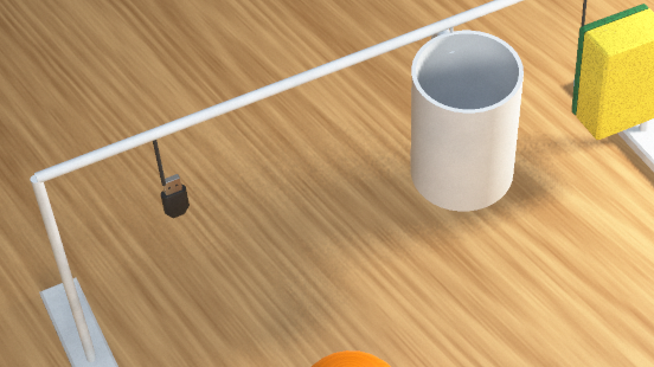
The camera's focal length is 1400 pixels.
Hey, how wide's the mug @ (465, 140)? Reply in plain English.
I'd say 72 mm.
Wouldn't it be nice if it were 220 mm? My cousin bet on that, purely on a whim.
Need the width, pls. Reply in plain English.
Just about 72 mm.
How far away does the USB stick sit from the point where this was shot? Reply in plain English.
Looks like 946 mm.
